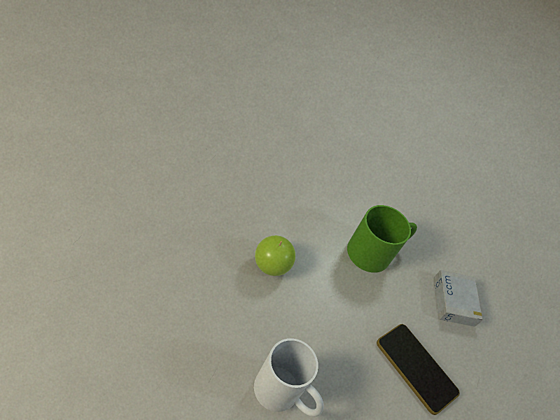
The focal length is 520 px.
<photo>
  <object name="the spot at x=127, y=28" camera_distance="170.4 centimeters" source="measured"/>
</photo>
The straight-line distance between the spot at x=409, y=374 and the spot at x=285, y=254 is 38.4 centimeters.
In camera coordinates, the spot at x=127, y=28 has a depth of 170.4 centimeters.
